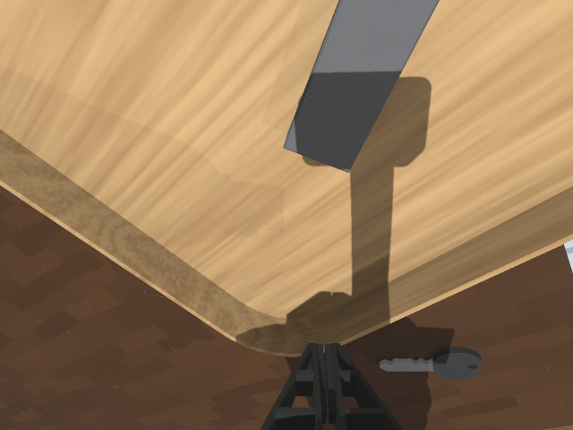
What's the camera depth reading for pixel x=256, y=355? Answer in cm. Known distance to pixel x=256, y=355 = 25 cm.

25

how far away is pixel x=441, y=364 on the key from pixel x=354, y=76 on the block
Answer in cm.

16.8

